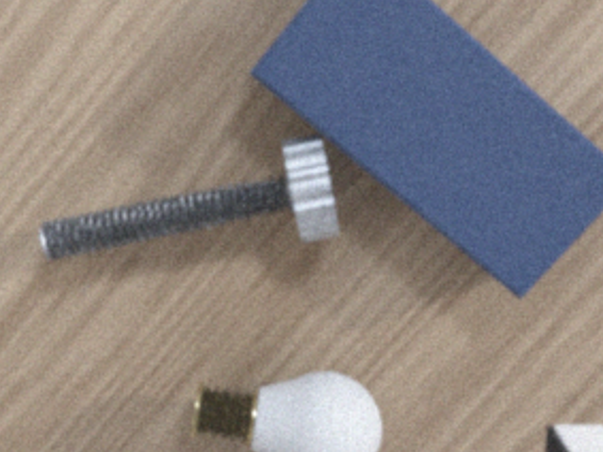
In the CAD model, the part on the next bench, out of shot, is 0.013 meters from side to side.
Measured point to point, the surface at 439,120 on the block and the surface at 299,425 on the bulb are 0.061 meters apart.
